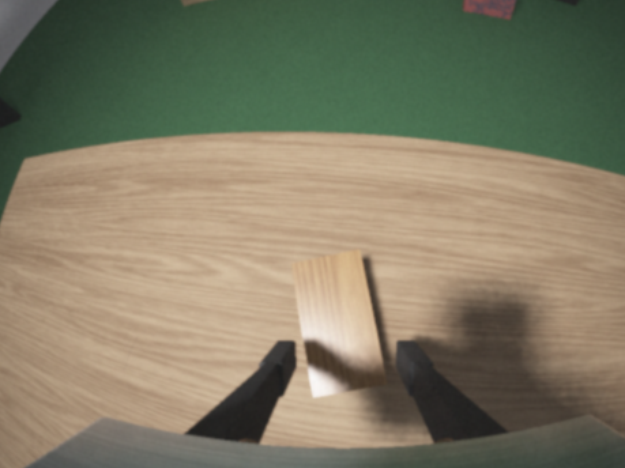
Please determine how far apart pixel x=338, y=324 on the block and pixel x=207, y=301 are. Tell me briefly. About 10.3cm, straight-line.
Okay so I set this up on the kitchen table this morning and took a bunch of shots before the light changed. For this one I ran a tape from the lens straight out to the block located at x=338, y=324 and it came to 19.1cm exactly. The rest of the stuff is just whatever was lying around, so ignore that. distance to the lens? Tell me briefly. 19.1cm.
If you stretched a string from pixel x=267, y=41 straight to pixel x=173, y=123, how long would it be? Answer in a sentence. I get 54.2cm.
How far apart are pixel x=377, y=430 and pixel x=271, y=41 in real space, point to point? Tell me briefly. Straight line: 151cm.
